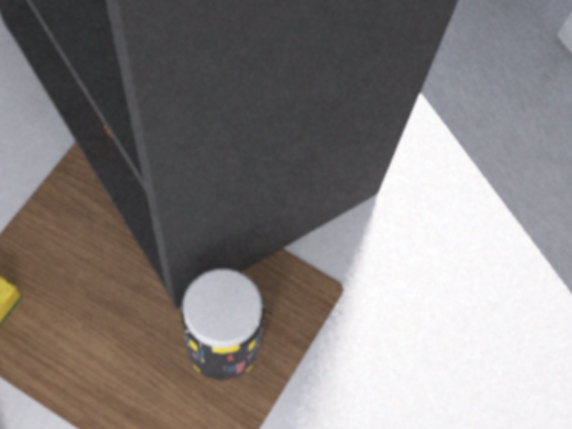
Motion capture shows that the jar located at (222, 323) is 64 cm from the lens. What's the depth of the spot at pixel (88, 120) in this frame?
82.8 cm
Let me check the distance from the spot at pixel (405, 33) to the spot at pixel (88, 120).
39.3 cm
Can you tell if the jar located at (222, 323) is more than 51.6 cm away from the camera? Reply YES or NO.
YES
